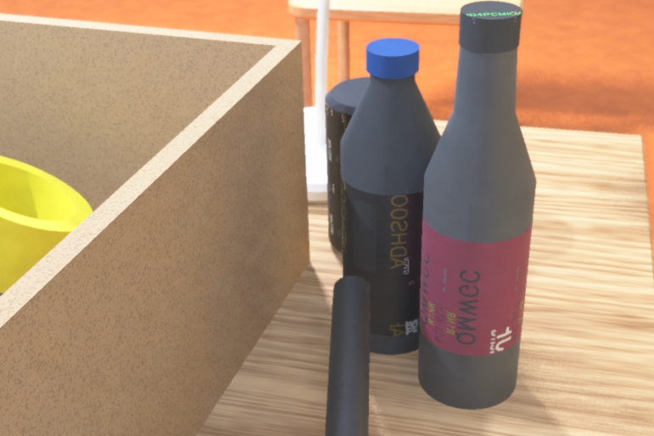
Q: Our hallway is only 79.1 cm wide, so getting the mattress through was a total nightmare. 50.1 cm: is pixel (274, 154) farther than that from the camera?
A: Yes.
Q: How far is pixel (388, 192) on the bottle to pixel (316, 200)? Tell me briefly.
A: Somewhere around 23.1 cm.
